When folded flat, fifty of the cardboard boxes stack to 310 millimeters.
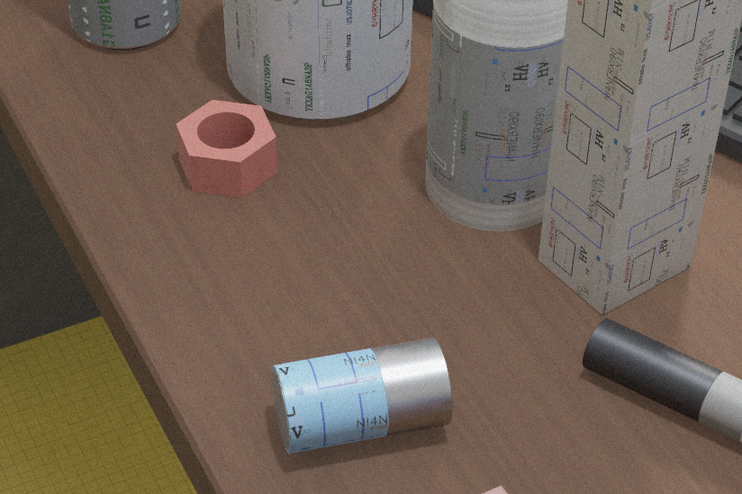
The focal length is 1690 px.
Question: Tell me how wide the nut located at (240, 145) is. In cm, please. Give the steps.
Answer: Depth ≈ 72.6 cm
Edge pixels: (178, 148), (275, 148)
Span in the image = 275 − 178 = 97 px
Actual span = depth × span in the image ÷ focal length = 72.6 × 97 ÷ 1690 = 4.2 cm
